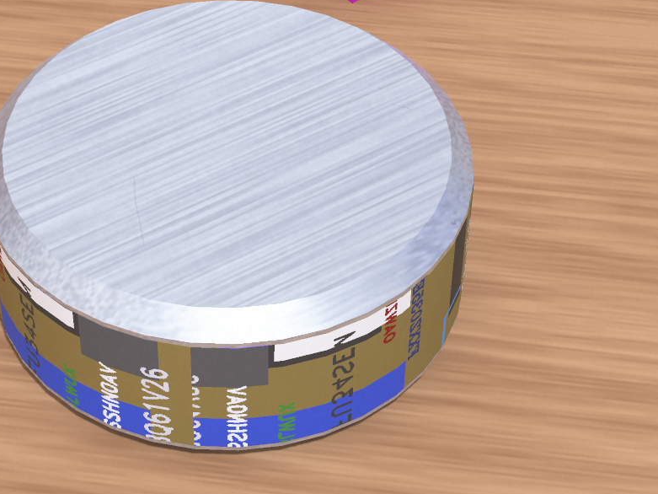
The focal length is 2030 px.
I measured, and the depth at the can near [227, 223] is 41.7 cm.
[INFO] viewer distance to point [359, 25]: 53 cm
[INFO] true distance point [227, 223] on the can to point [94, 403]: 4.8 cm
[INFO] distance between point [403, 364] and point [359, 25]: 13 cm
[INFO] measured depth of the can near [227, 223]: 41.7 cm
